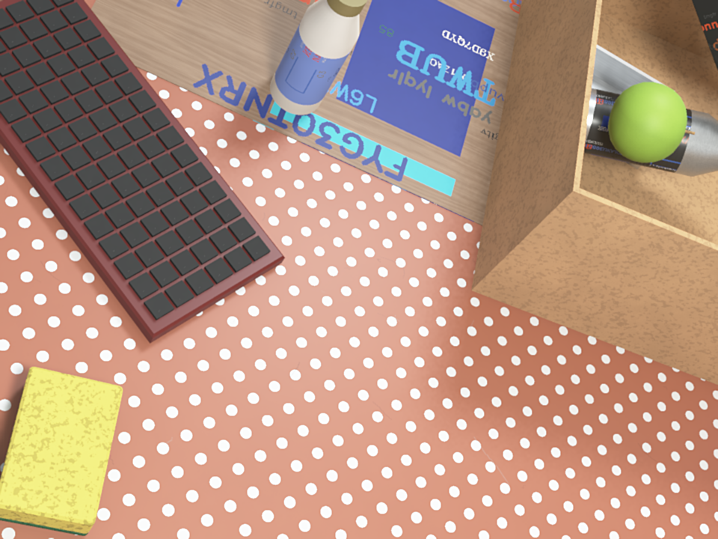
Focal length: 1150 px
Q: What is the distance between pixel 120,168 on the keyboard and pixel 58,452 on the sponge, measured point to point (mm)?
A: 236 millimeters
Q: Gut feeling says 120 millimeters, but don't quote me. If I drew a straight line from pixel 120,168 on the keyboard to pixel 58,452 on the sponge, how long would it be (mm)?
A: 236 millimeters
